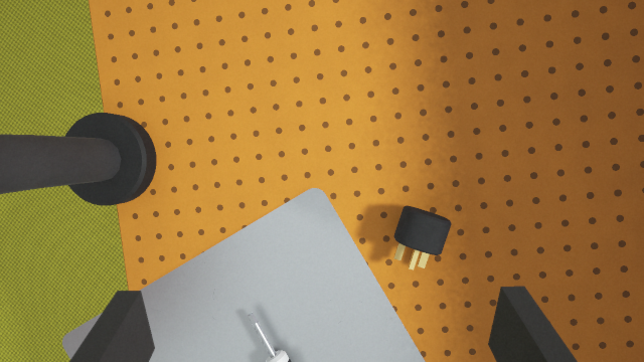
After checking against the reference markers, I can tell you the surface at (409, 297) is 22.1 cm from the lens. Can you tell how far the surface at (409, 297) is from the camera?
22.1 cm.
